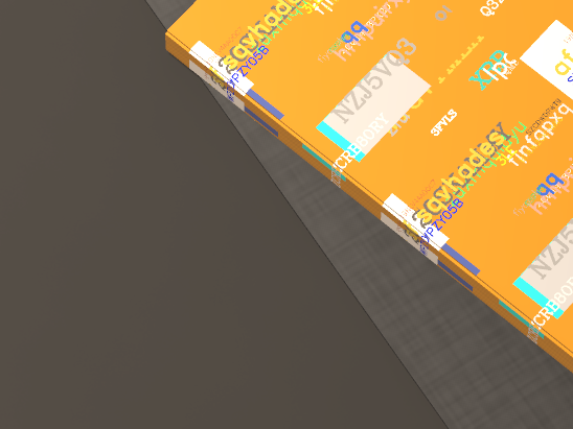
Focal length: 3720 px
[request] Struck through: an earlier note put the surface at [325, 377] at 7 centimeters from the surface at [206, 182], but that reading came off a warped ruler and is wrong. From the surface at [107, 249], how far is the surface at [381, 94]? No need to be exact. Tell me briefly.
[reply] Roughly 10 centimeters in a straight line.
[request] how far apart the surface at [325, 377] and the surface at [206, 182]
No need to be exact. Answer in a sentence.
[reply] I'd say 8 centimeters.
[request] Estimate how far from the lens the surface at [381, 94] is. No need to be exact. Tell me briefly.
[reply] Close to 120 centimeters.
